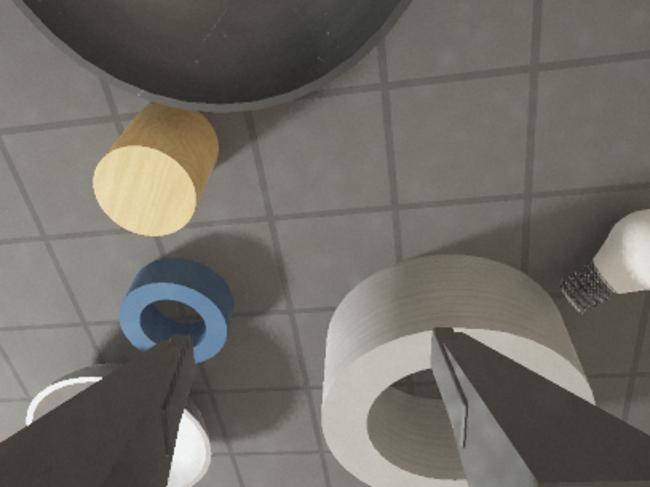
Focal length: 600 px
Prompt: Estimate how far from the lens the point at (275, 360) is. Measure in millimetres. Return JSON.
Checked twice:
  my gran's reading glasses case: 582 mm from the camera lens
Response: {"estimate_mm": 318}

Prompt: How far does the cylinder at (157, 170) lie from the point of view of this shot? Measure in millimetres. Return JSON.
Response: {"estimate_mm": 208}

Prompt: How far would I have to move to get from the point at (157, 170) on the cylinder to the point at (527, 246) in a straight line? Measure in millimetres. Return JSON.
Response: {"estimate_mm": 162}

